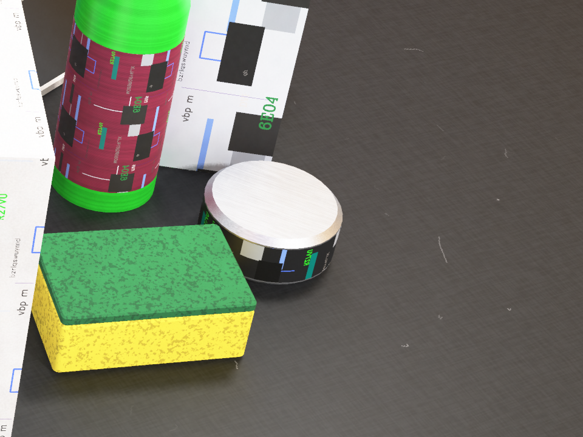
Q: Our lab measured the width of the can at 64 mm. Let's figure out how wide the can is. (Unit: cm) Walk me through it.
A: Actual span ≈ 6.4 cm (your figure)
No estimate is needed, so the answer is 6.4 cm.
